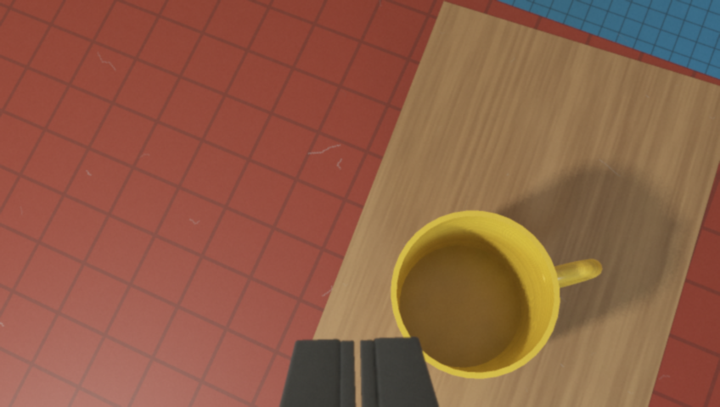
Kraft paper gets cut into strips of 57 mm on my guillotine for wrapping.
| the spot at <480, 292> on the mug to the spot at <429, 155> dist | 105 mm. |
